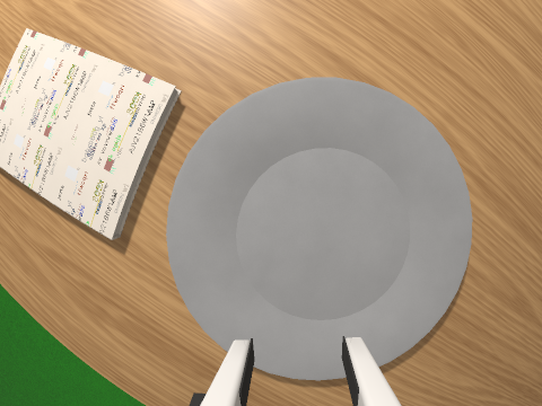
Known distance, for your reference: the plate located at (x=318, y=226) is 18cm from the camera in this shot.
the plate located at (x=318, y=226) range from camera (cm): 18
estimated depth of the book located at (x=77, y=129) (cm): 17
